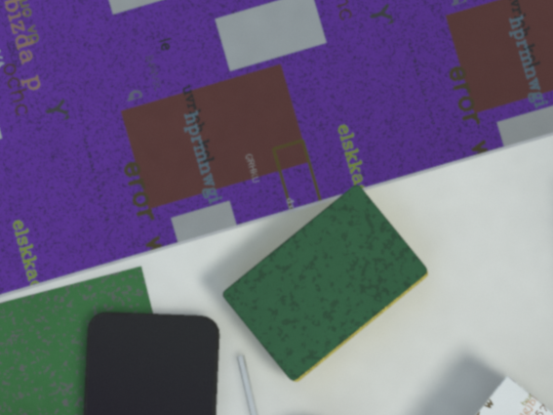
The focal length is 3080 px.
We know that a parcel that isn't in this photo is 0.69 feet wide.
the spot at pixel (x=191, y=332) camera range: 6 feet.
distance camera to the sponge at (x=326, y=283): 6 feet.
